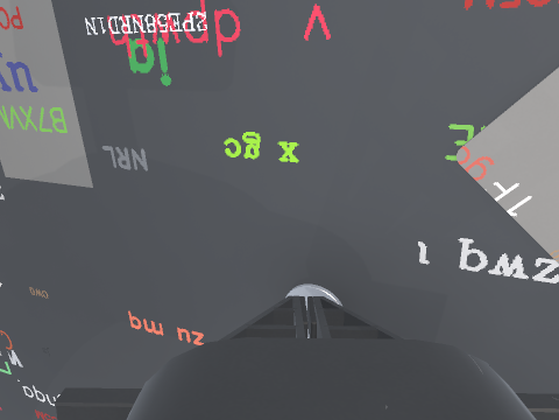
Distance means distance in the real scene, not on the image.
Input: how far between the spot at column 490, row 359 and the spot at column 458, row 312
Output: 2 cm
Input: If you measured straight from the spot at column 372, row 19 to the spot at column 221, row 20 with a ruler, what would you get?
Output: 4.6 cm
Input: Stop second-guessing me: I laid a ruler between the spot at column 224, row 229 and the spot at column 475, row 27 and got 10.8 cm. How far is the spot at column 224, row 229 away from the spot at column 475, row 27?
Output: 10.8 cm
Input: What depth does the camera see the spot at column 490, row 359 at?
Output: 15.4 cm
